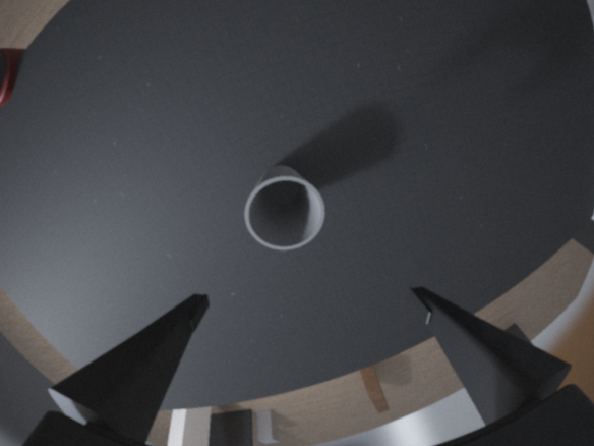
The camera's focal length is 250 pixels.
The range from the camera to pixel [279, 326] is 0.375 m.
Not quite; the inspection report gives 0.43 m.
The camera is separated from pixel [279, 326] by 0.43 m.
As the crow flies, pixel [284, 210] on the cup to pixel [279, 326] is 0.236 m.
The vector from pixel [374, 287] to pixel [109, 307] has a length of 0.503 m.
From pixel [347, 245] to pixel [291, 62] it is 0.261 m.
